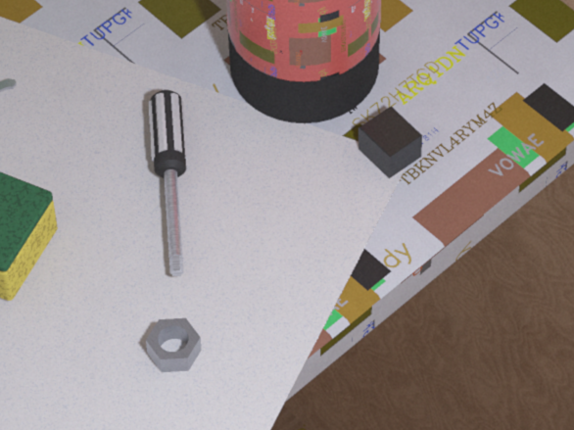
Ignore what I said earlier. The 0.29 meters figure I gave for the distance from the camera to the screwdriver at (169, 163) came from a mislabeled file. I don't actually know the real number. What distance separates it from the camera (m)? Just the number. 1.46
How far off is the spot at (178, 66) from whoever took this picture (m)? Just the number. 1.53
